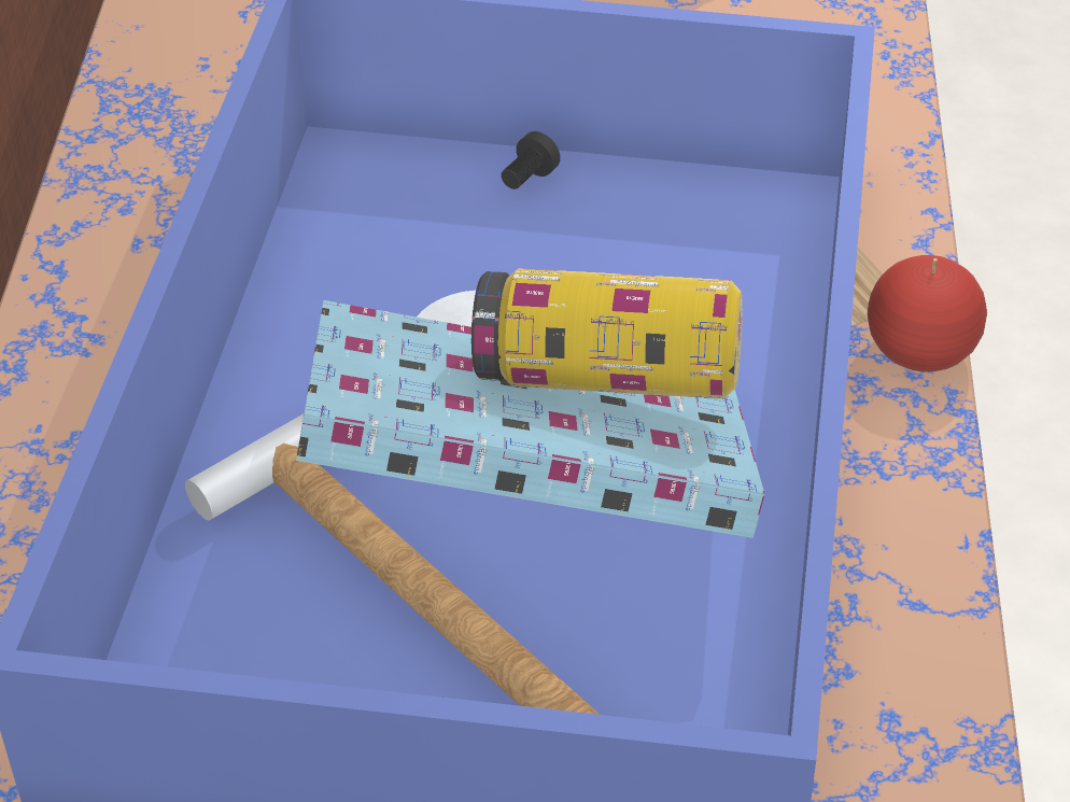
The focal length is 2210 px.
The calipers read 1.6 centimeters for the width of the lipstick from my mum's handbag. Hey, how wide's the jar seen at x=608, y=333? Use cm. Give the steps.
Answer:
Distance from the camera ≈ 122.1 cm
Endpoints: (602, 390), (609, 273)
Apparent size = √((609 - 602)² + (390 - 273)²) = 117 px
Actual size = distance from the camera · apparent size / focal length = 122.1 · 117 / 2210 = 6.5 cm
